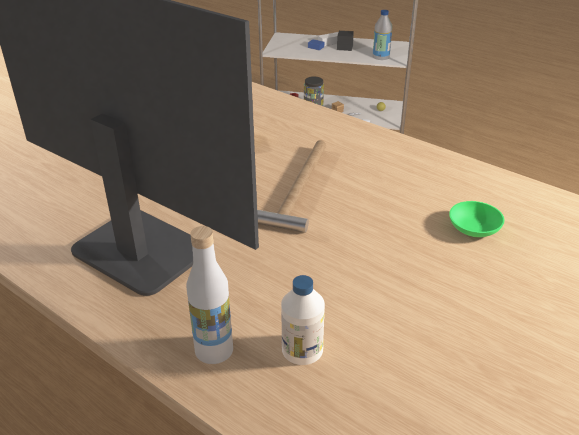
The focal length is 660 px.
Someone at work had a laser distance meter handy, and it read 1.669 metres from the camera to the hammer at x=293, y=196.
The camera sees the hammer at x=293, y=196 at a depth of 1.669 metres.
